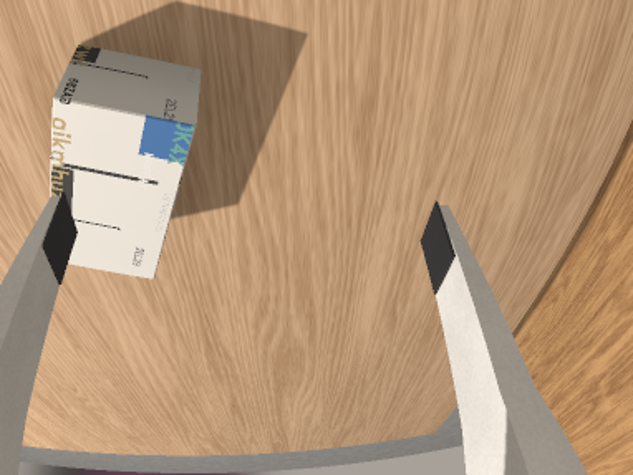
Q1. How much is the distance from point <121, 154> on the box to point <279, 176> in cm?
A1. 11.6

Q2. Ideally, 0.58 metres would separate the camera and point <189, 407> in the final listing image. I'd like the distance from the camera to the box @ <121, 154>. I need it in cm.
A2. 22.3

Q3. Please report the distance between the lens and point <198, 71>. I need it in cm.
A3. 24.4

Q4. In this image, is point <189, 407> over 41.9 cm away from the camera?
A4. Yes

